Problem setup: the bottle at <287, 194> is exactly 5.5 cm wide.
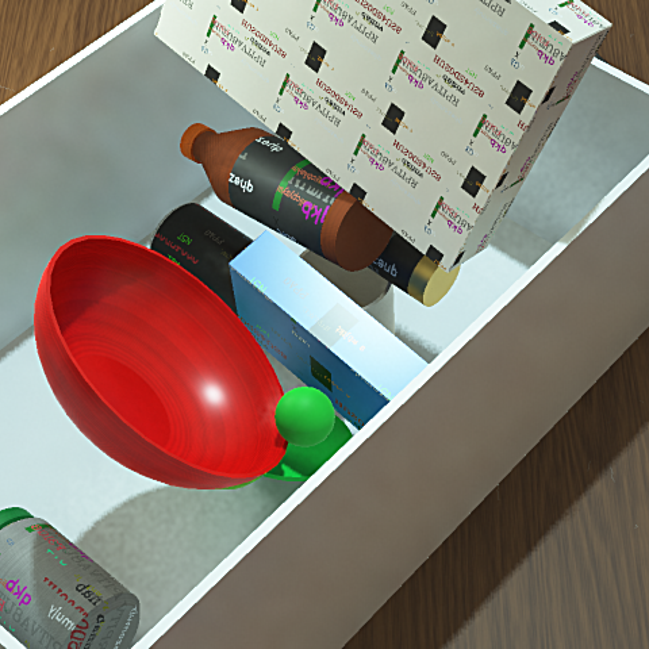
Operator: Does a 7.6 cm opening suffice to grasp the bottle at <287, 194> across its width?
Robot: Yes.
